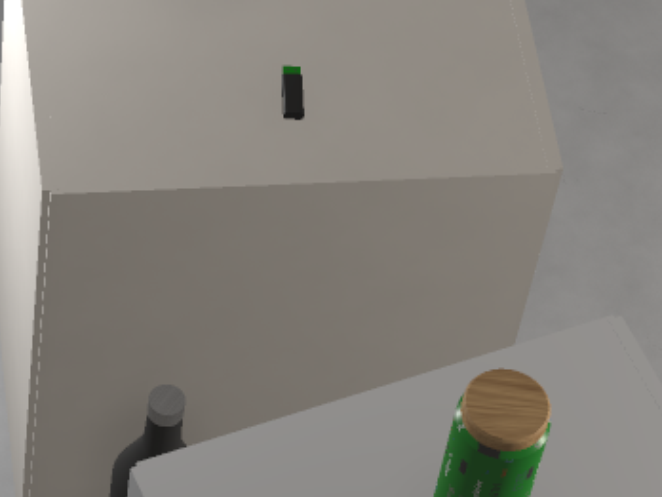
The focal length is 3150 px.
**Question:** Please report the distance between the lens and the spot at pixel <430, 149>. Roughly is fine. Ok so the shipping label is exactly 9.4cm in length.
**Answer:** 246cm.

